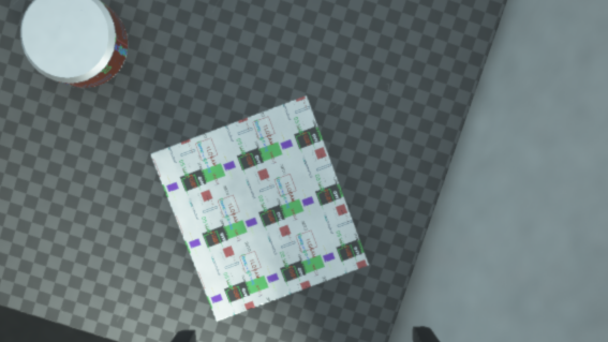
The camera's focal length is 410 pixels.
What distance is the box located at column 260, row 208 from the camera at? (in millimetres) Somewhere near 362 mm.
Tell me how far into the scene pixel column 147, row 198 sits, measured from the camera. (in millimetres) Roughly 410 mm from the viewpoint.
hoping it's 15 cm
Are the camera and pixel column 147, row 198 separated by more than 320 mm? yes
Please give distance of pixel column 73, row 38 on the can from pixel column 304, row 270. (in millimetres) I get 293 mm.
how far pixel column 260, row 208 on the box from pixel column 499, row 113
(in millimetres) Approximately 223 mm.
